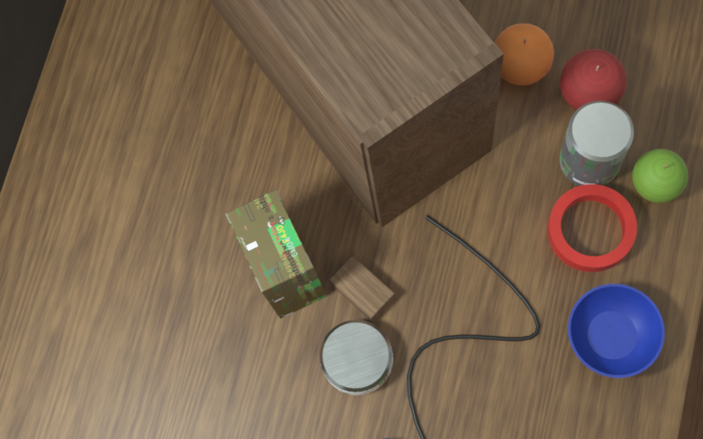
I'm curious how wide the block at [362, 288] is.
4 cm
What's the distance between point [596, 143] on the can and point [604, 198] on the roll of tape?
10 cm
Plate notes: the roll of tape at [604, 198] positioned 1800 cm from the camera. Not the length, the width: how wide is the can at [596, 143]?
7 cm
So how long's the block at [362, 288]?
7 cm
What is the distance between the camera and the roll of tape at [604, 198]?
I think there's been a mix-up: it looks like 140 cm, not 1800 cm.
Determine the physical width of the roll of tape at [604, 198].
10 cm
